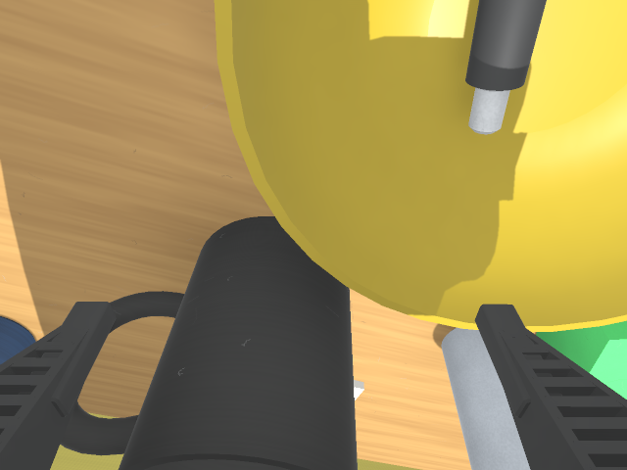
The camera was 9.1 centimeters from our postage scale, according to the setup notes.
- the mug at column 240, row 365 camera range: 10.4 centimeters.
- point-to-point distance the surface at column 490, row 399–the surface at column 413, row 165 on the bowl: 10.1 centimeters.
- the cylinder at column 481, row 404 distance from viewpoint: 16.1 centimeters.
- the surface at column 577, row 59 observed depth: 11.1 centimeters.
